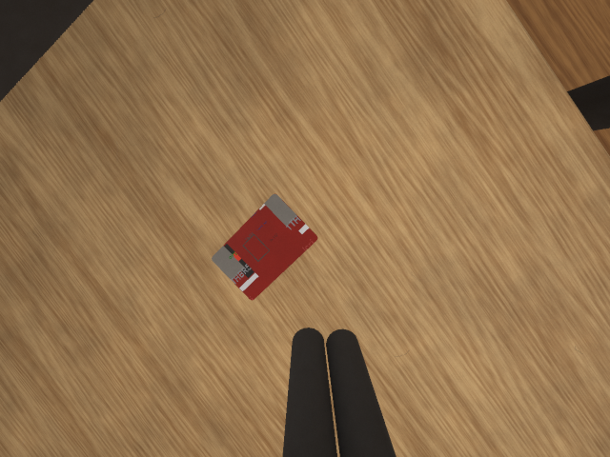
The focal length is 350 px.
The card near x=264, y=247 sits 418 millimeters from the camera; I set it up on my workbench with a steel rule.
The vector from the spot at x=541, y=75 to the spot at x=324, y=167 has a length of 228 millimeters.
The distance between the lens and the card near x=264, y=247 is 418 millimeters.
